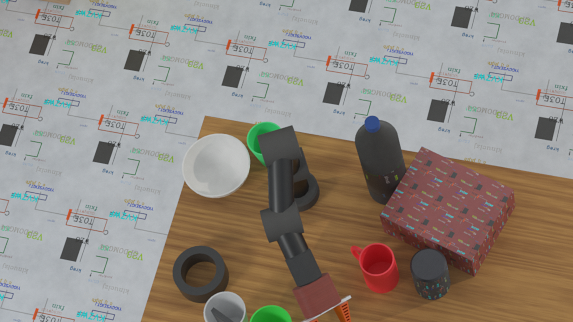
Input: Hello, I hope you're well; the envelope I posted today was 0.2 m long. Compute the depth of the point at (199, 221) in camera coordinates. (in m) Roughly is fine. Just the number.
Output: 3.6
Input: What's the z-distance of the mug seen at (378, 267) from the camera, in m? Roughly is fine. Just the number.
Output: 3.5
